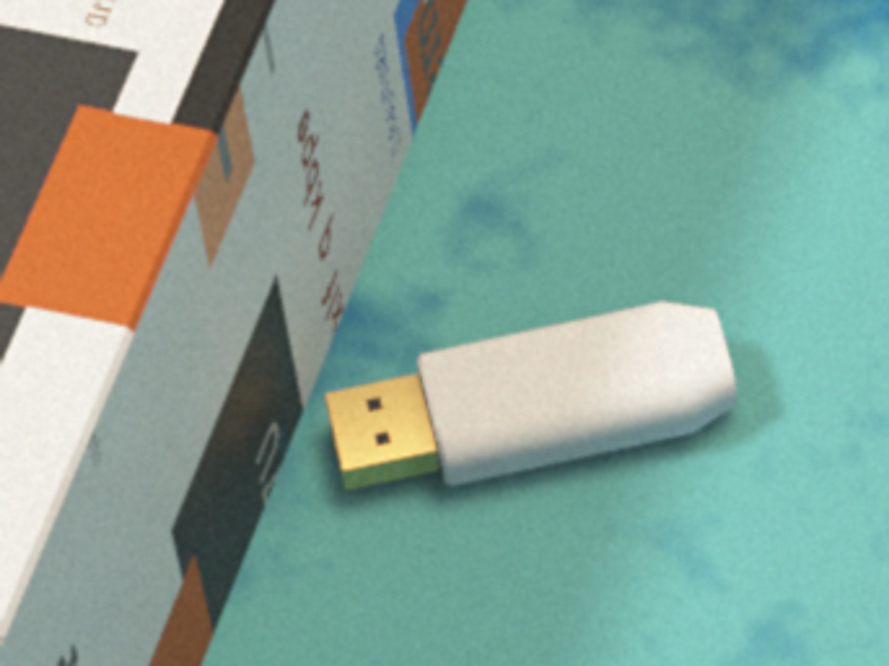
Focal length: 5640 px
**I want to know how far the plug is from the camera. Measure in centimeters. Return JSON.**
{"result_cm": 68.6}

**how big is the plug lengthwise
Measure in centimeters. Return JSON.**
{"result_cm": 4.9}

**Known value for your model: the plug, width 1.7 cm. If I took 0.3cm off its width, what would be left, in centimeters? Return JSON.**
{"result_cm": 1.4}

